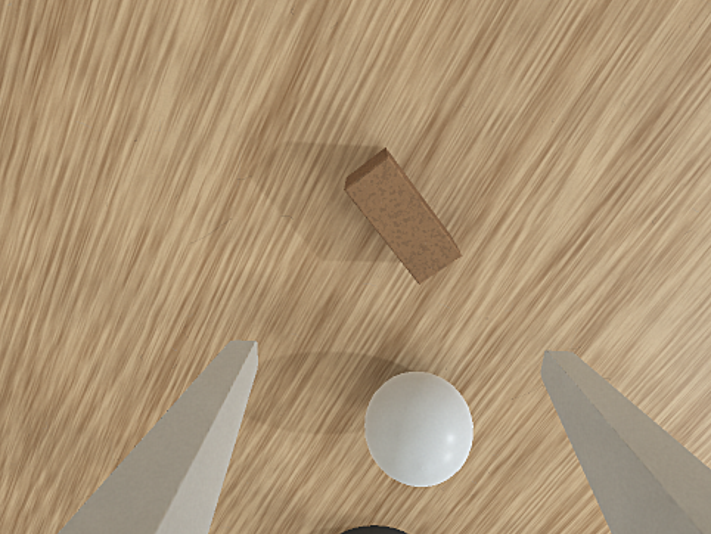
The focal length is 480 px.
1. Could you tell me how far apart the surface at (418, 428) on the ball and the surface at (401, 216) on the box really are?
0.118 metres
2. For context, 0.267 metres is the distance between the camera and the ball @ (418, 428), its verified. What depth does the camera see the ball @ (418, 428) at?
0.267 metres
